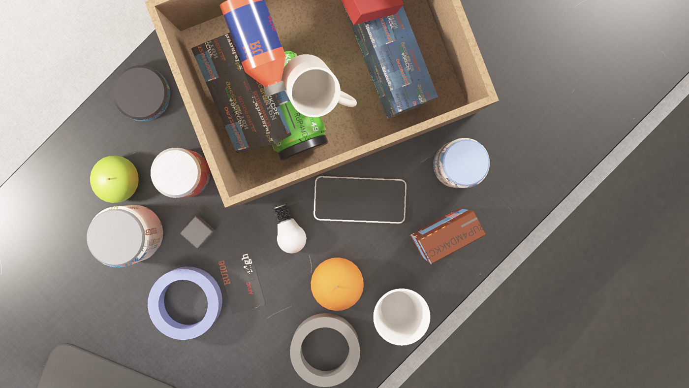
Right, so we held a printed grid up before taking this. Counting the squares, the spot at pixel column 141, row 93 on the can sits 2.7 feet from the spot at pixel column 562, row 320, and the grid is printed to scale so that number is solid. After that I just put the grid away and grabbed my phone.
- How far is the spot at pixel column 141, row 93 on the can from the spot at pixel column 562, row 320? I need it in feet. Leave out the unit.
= 2.7
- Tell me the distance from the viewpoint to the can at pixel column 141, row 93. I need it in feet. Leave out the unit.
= 5.1
